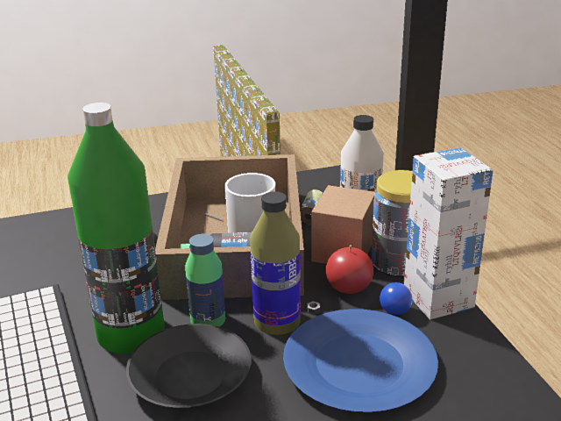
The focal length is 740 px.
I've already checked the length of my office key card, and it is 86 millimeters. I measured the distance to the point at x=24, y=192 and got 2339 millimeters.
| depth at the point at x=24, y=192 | 2339 millimeters |
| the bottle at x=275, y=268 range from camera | 676 millimeters |
